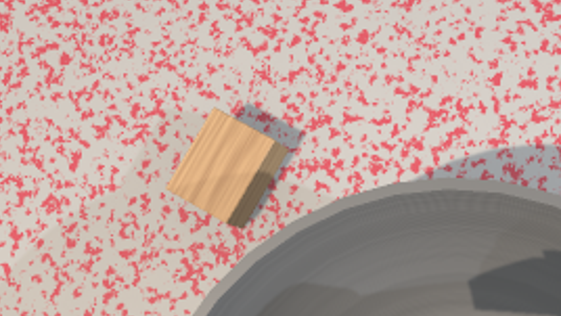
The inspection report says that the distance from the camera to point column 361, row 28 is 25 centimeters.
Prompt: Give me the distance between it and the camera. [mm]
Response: 250

